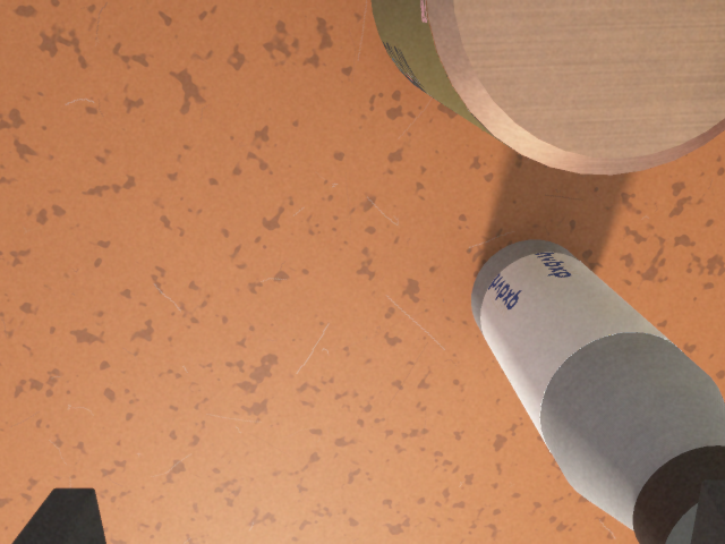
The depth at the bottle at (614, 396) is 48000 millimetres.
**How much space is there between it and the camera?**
I think there's been a mix-up: it looks like 168 millimetres, not 48000 millimetres.

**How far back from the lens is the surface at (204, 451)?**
Roughly 279 millimetres.

